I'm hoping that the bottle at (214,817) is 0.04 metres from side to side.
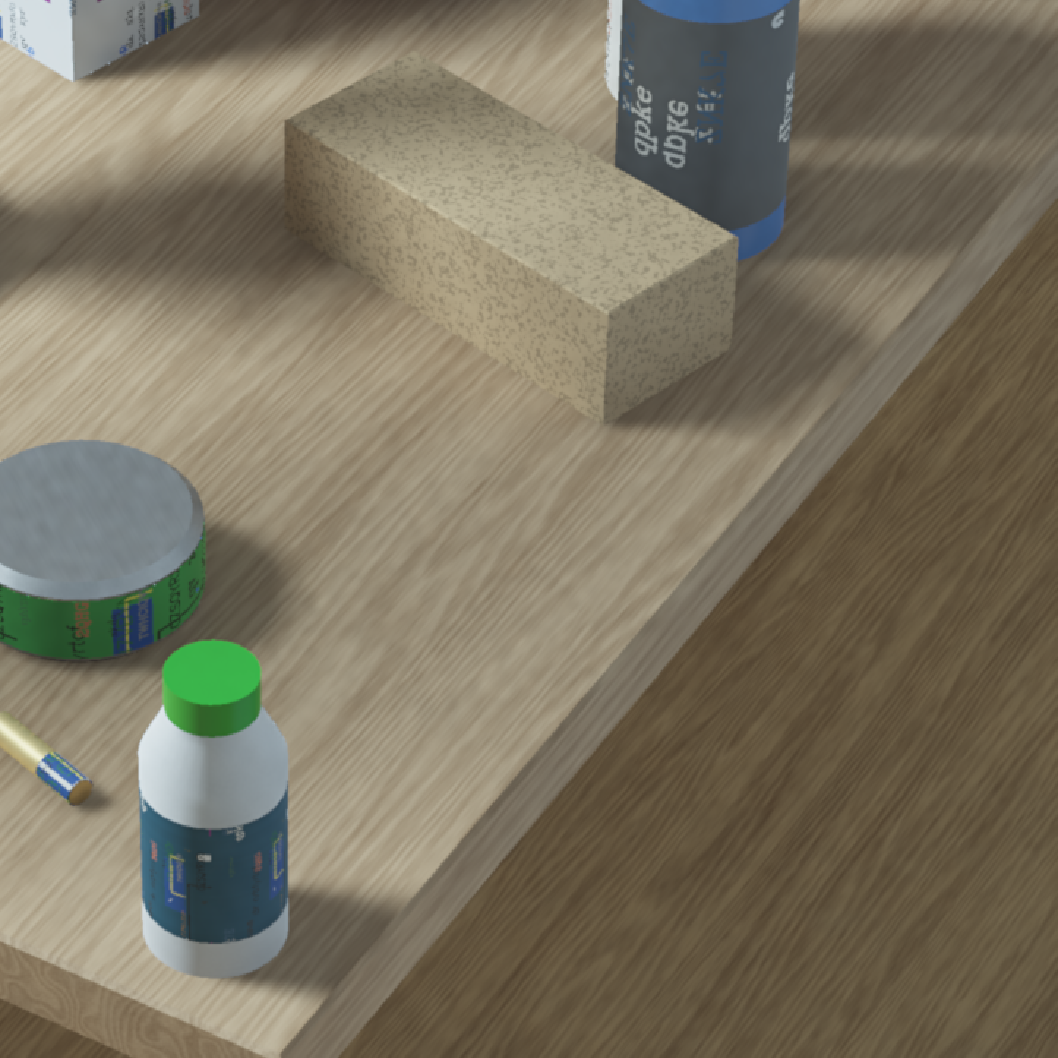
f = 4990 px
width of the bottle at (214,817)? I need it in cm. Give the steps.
Depth ≈ 153.6 cm
Endpoints: (141, 809), (287, 809)
Size in pixels = 287 - 141 = 146 px
Actual size = depth × size in pixels / focal length = 153.6 × 146 / 4990 = 4.5 cm
